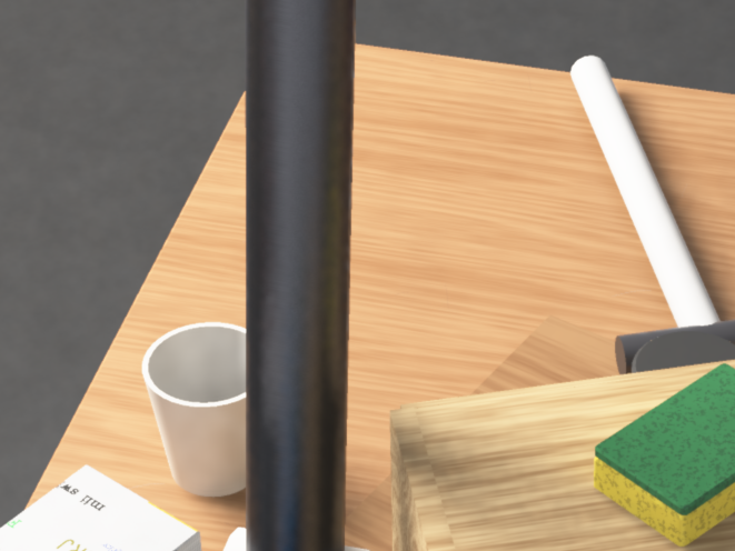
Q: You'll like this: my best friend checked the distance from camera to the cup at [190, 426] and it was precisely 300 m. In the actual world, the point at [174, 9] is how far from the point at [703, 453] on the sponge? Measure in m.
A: 2.14 m
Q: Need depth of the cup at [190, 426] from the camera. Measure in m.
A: Roughly 1.56 m. The 300 m figure must have the wrong number or unit.
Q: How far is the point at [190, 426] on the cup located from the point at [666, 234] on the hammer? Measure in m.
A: 0.36 m
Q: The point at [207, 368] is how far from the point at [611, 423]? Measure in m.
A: 0.36 m
